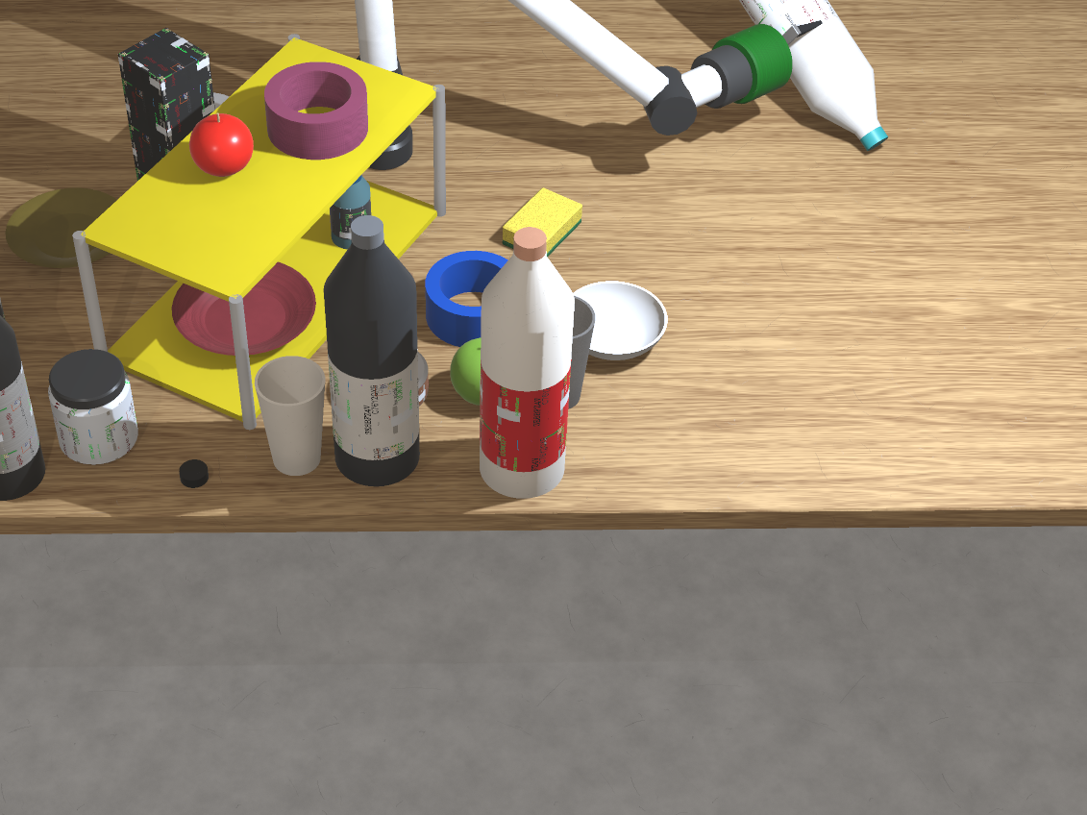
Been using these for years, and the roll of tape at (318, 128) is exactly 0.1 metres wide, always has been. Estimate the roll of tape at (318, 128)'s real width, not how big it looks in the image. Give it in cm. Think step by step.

True span = 10.0 cm (your figure)
There's nothing to calculate: the width is 10.0 cm.
